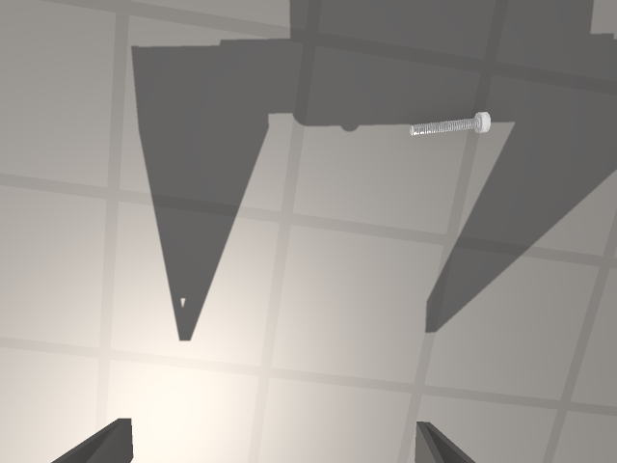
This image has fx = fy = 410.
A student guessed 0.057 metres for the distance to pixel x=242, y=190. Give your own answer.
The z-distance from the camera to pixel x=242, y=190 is 0.123 metres.
